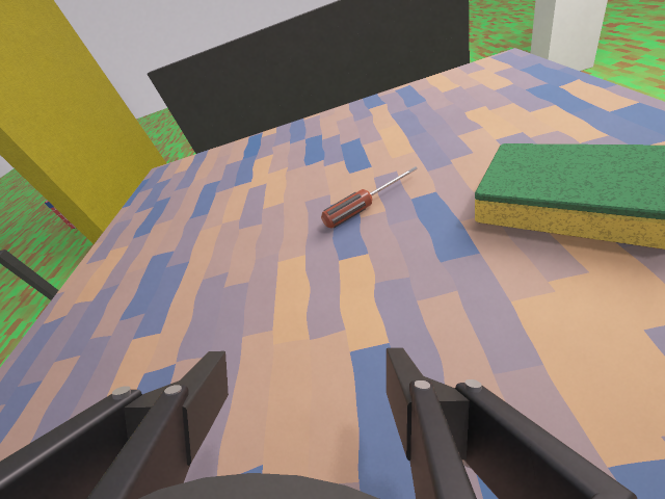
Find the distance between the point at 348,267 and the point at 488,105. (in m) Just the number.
0.286
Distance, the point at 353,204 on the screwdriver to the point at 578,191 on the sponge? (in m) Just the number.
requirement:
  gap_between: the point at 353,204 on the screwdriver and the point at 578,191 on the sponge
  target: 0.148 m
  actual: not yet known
0.161
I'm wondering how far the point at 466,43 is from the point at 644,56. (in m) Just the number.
1.731
